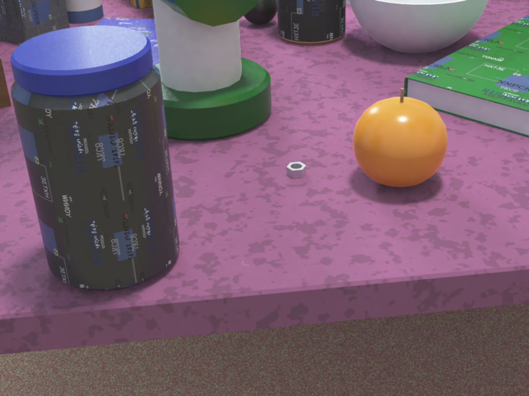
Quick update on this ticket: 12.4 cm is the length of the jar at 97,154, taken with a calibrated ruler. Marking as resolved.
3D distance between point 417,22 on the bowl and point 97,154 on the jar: 34.2 cm
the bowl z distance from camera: 60 cm
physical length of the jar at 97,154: 12.4 cm
